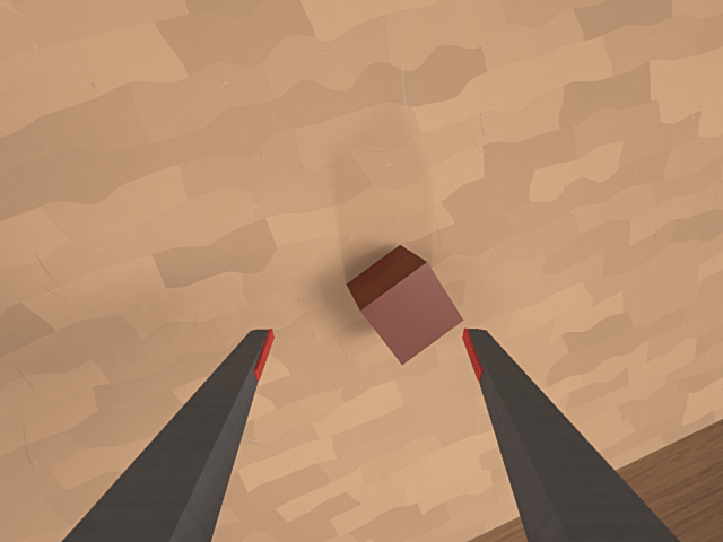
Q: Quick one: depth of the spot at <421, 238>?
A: 21.2 centimeters.
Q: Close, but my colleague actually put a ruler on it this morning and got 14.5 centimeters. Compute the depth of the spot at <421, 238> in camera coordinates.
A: The camera is 14.5 centimeters from the spot at <421, 238>.
